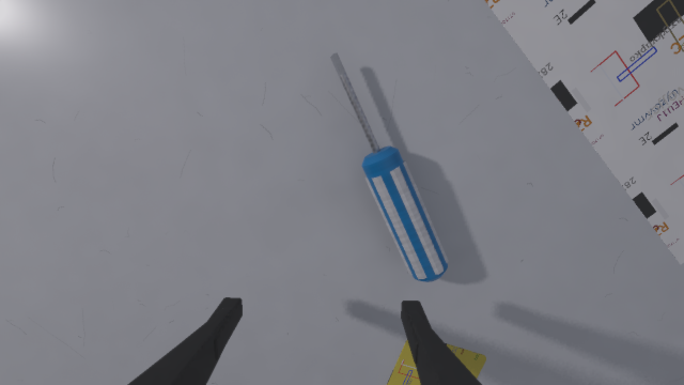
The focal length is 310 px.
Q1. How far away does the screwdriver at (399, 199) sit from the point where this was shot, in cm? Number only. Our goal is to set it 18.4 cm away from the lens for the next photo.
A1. 15.3

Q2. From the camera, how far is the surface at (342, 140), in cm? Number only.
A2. 16.8

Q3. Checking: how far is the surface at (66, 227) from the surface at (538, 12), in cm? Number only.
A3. 28.2

